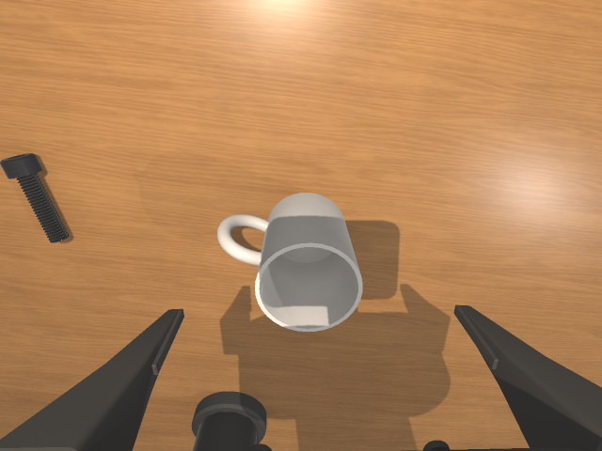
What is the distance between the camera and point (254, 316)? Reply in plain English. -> The distance between the lens and point (254, 316) is 36.7 cm.
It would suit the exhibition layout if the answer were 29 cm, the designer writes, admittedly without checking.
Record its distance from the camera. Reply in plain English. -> Relative to the camera, point (254, 316) sits at a depth of 36.7 cm.
